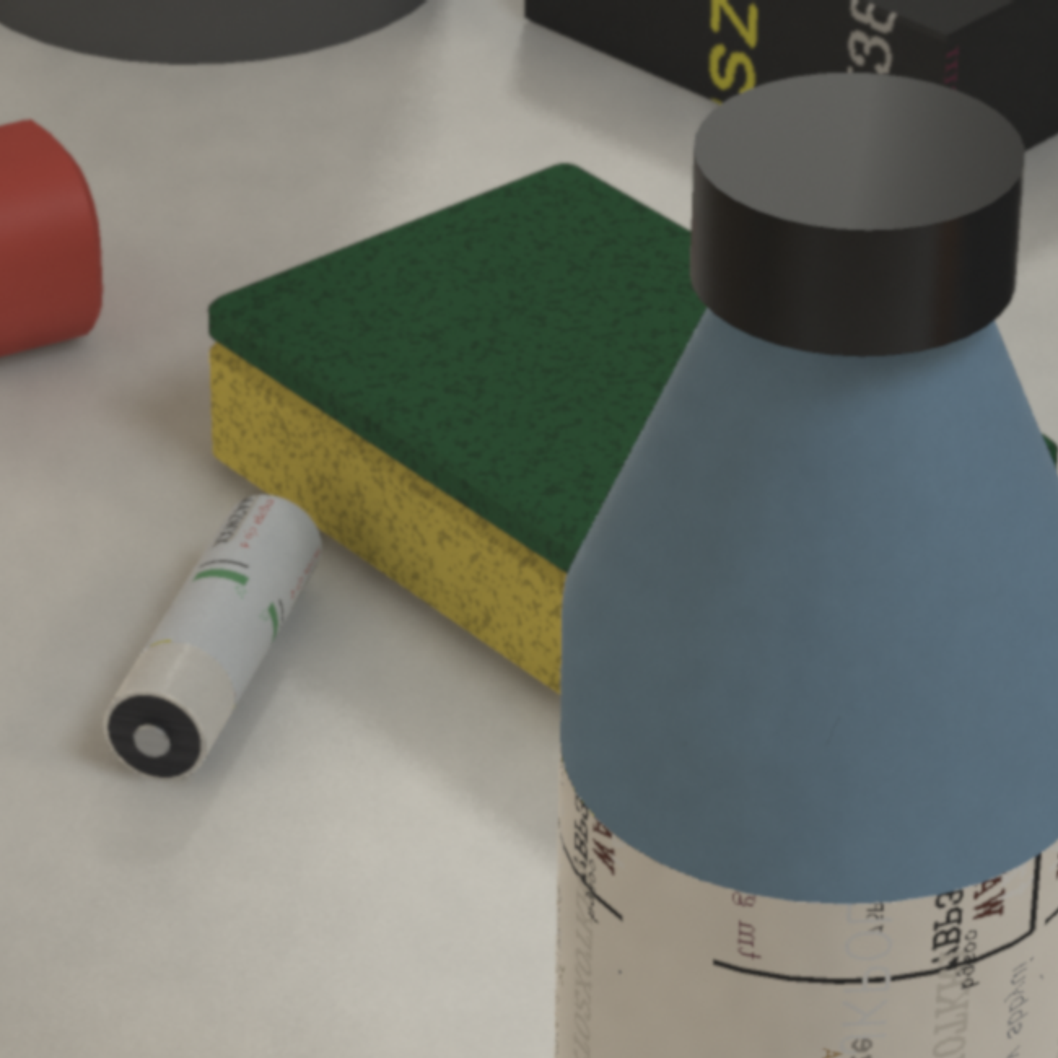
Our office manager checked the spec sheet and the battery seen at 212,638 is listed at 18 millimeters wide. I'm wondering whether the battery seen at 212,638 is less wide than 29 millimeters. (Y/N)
Y

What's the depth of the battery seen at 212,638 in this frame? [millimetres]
852

